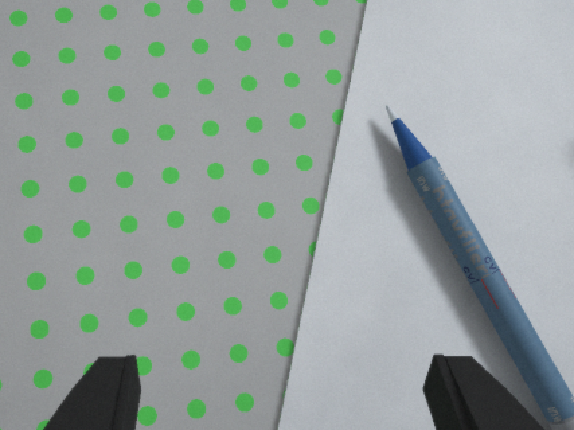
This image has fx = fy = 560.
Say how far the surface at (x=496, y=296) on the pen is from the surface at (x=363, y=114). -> 0.08 m
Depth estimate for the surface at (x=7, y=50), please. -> 0.19 m
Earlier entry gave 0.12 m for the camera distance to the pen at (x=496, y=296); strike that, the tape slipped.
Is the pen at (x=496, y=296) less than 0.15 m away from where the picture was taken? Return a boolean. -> False
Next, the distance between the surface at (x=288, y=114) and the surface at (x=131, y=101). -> 0.06 m
